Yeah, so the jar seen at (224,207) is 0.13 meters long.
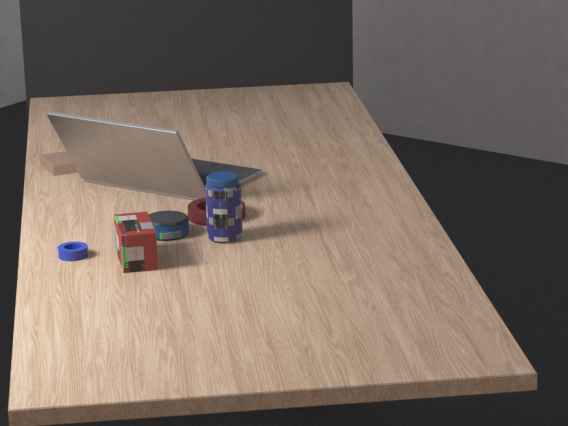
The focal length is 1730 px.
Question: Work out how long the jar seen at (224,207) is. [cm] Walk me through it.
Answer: Physical span ≈ 13.0 cm (as stated)
There's nothing to calculate: the length is 13.0 cm.
